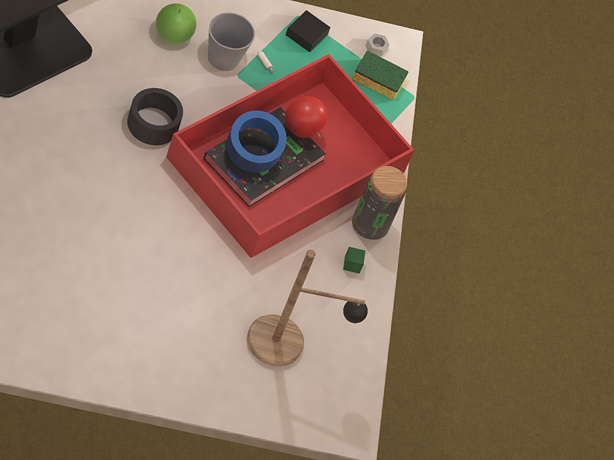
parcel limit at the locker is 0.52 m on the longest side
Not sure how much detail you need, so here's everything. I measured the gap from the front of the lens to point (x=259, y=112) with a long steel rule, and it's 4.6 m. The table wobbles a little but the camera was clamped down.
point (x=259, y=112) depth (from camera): 4.6 m
